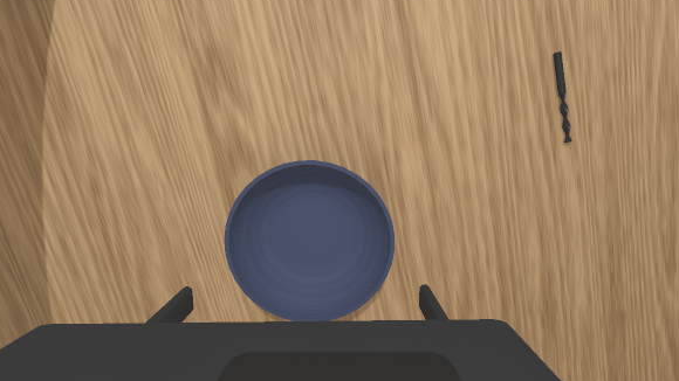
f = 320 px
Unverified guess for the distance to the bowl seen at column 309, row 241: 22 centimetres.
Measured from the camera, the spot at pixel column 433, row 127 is 23.8 centimetres away.
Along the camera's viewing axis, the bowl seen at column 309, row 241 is 24.8 centimetres out.
